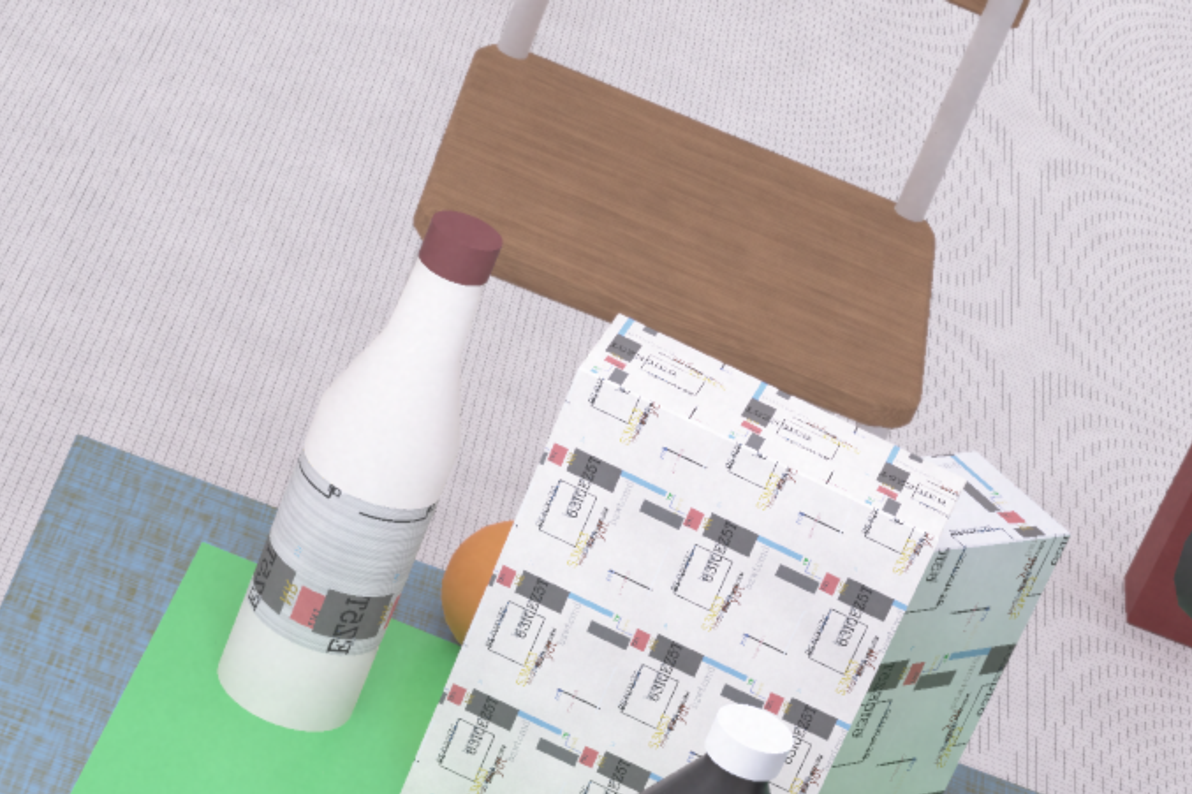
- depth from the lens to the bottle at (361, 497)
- 1.72 m
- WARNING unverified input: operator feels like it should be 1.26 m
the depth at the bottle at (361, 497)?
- 1.72 m
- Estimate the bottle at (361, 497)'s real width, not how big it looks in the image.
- 0.06 m
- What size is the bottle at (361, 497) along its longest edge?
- 0.24 m
